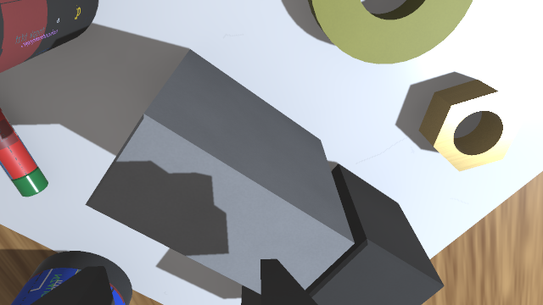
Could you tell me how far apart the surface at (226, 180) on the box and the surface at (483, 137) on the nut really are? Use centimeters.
15.1
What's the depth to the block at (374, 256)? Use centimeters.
16.3
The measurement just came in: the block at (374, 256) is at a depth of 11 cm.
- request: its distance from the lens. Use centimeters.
11
